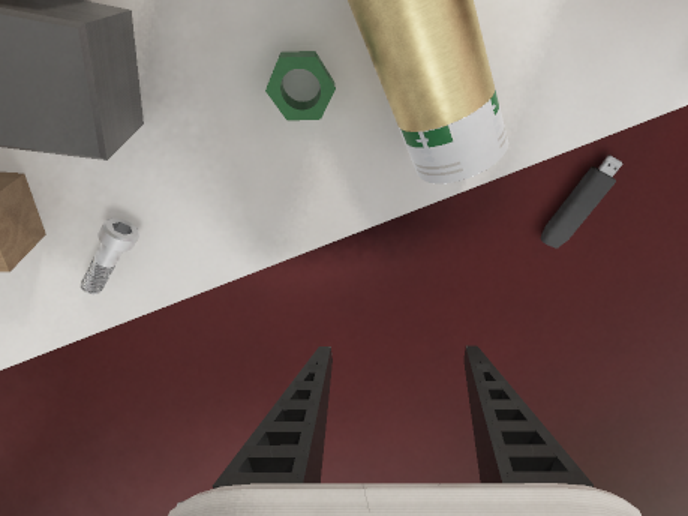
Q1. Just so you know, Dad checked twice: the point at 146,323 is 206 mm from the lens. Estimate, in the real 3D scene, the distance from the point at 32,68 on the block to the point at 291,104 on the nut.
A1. 66 mm

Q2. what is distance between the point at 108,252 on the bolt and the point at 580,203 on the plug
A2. 189 mm

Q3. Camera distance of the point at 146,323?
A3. 206 mm

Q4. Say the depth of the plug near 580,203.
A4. 173 mm

